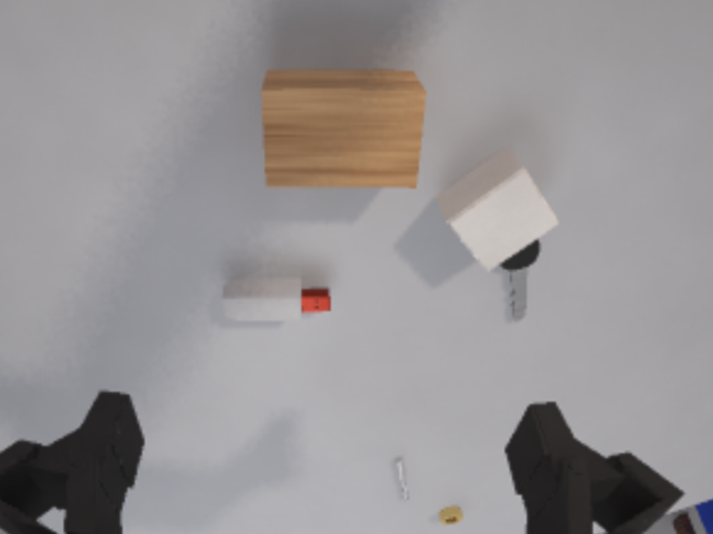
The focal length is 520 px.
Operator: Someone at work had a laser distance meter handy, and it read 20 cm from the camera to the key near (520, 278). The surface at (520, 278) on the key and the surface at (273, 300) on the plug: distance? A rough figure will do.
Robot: 10 cm.
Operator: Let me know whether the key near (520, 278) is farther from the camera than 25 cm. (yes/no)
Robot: No.
